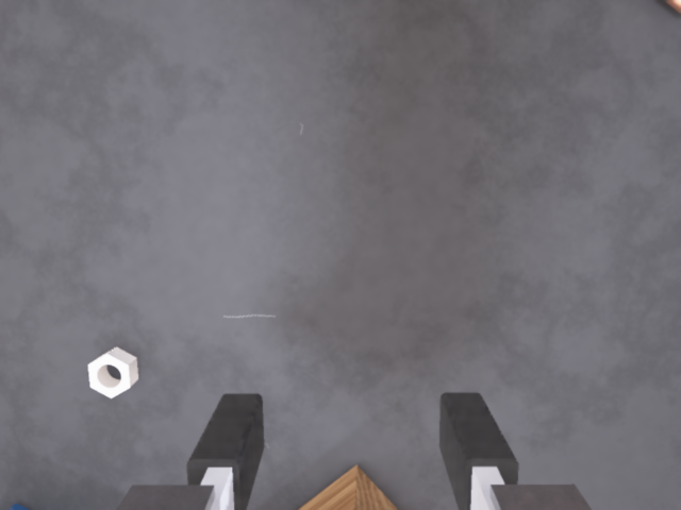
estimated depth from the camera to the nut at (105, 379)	8.7 inches
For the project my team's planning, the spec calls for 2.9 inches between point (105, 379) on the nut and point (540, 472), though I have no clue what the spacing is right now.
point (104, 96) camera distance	8 inches
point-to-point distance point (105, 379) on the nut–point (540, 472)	7.1 inches
